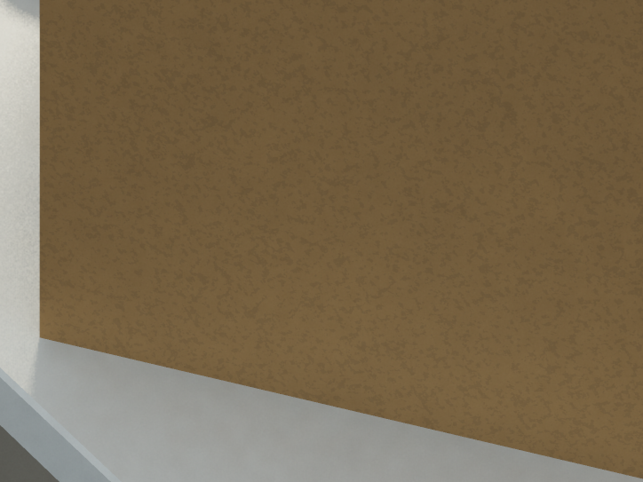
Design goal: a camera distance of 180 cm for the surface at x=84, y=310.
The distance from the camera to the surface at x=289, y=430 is 118 cm.
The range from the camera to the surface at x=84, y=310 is 120 cm.
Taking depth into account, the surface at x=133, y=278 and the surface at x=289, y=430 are 8 cm apart.
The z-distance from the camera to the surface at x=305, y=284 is 116 cm.
